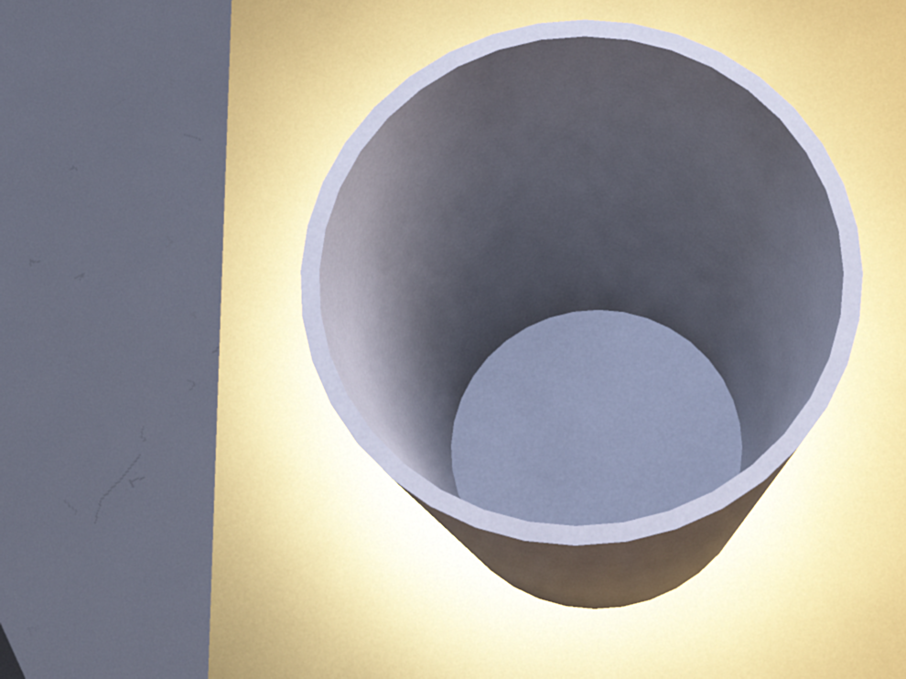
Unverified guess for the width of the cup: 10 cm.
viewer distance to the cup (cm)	48
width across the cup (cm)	9
